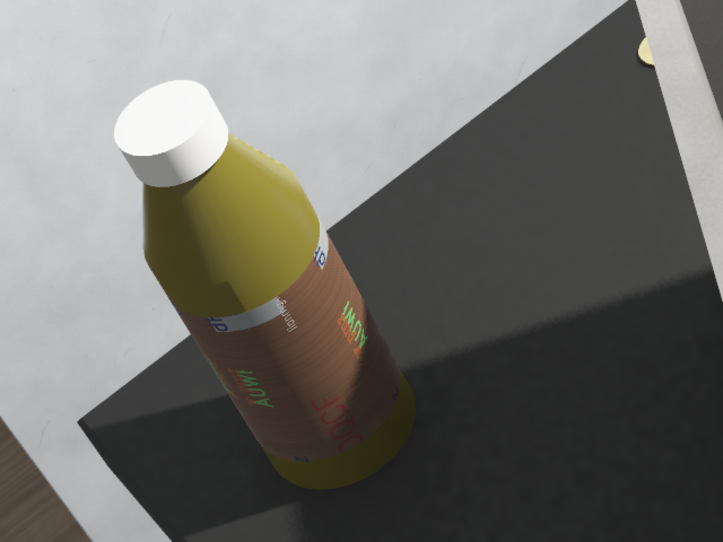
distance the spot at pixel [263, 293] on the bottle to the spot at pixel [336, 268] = 32 millimeters
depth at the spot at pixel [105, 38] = 1136 millimeters
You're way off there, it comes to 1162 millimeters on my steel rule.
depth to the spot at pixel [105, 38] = 1162 millimeters
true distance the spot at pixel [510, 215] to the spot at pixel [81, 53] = 390 millimeters
